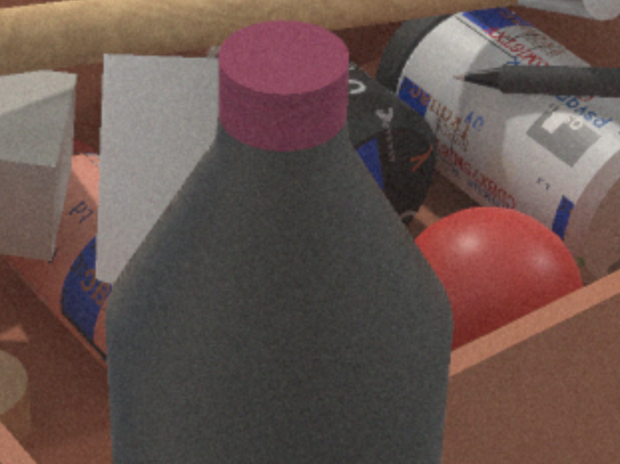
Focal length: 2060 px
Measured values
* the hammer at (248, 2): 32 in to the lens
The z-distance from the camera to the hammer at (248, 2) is 32 in.
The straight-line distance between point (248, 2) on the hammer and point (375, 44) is 8.4 in.
